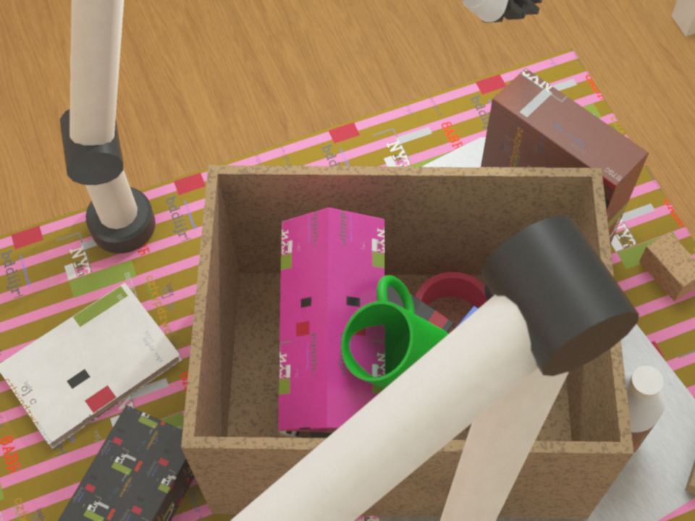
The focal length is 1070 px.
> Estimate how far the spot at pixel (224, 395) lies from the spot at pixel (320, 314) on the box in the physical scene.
22.2 cm
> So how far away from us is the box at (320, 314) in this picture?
98.7 cm
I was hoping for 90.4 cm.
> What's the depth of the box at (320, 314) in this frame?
98.7 cm
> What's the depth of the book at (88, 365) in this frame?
120.8 cm
